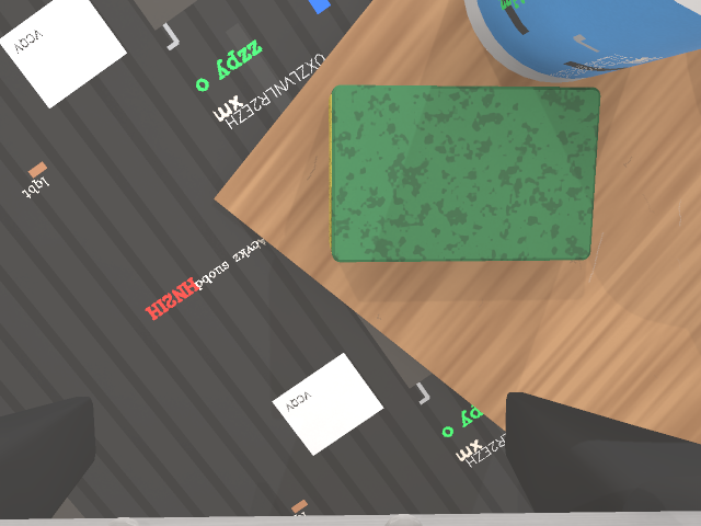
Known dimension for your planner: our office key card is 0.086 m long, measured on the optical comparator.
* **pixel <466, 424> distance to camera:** 0.259 m
